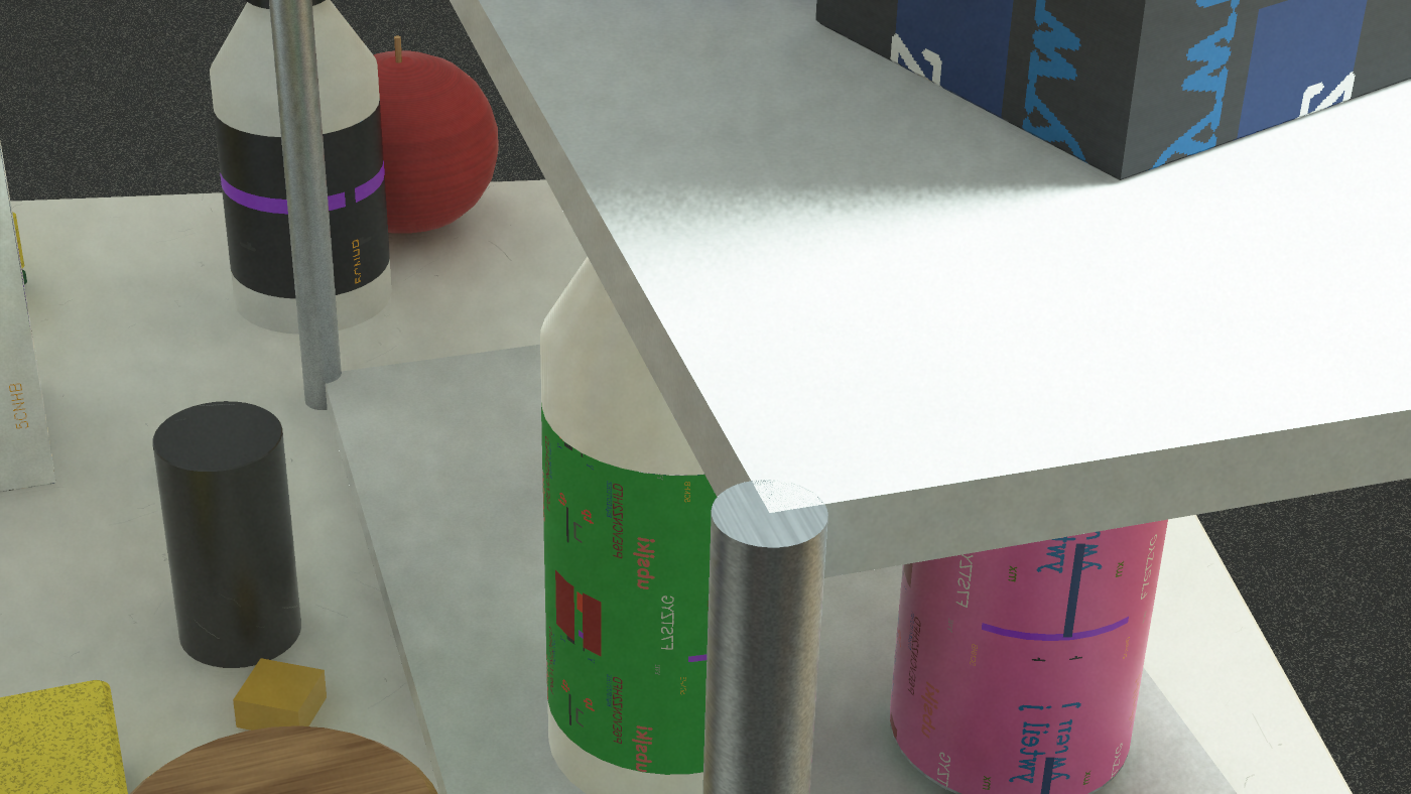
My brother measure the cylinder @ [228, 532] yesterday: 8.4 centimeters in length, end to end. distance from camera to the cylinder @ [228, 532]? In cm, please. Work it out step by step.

Physical size ≈ 8.4 cm (from the question)
Endpoints: (213, 402), (246, 666)
Apparent size = √((246 − 213)² + (666 − 402)²) = 266 px
Focal length ≈ 2160 px
Depth = focal length × physical size ÷ apparent size = 2160 × 8.4 ÷ 266 = 68.2 cm
